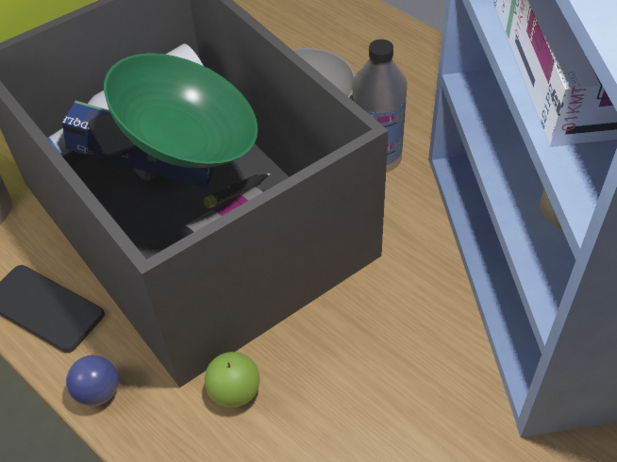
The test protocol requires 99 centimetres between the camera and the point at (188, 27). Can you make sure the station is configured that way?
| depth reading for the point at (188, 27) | 114 centimetres. |
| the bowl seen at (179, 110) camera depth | 98.2 centimetres. |
